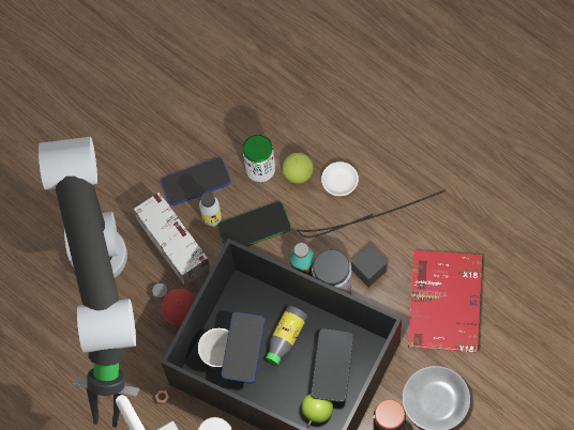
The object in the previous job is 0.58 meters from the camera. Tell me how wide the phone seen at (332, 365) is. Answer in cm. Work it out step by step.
Distance from the camera ≈ 377.3 cm
Opposite edges: (315, 363), (349, 367)
Span in the image = √((349 − 315)² + (367 − 363)²) = 34 px
Focal length ≈ 1810 px
Real span = distance from the camera × span in the image / focal length = 377.3 × 34 / 1810 = 7.1 cm
